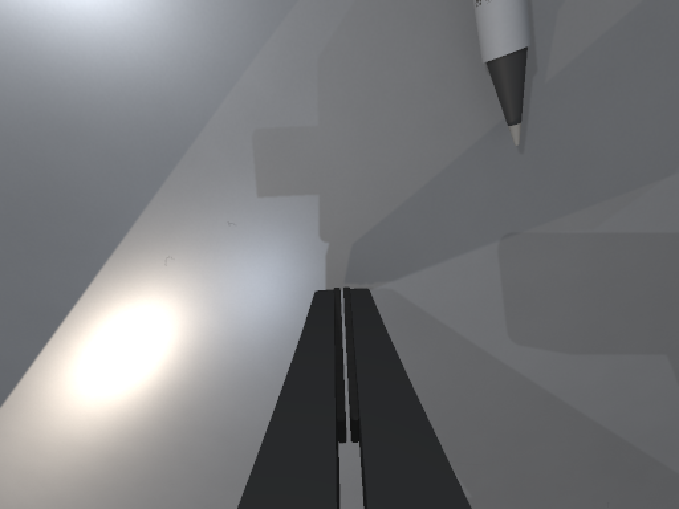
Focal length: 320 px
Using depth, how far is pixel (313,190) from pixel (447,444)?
Roughly 13.7cm in a straight line.
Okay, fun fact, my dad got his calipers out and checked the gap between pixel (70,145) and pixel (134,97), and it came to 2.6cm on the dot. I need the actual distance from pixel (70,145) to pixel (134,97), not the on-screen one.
The stated value is 2.6cm.
